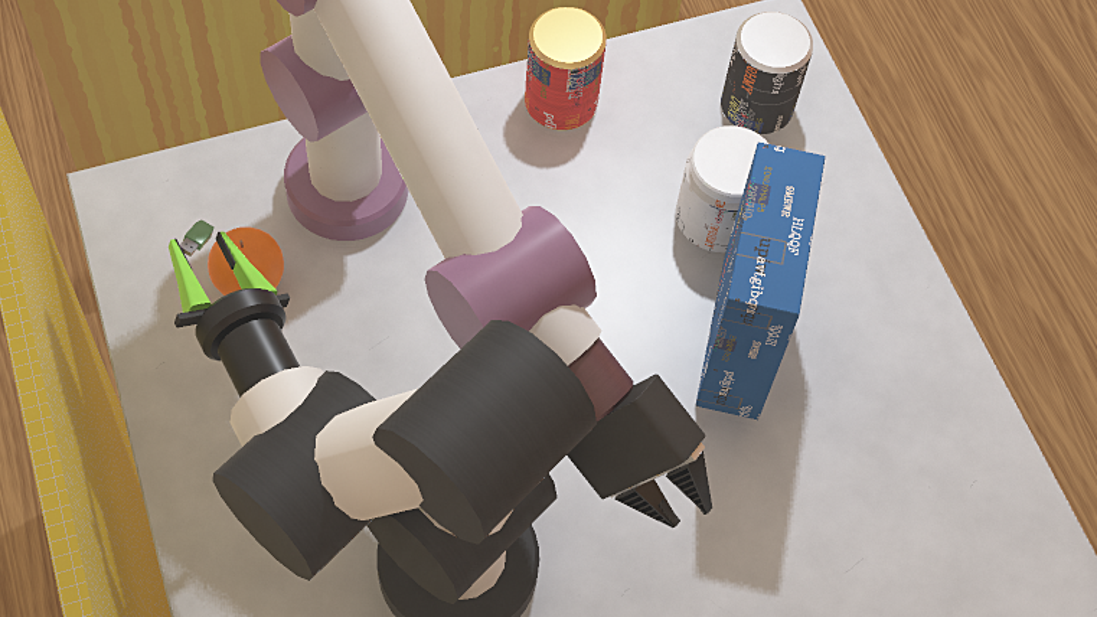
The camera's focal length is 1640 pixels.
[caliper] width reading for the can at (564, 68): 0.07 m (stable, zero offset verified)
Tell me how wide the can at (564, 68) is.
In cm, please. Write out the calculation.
Actual size: about 7.0 cm (given)
There's nothing to calculate: the width is 7.0 cm.
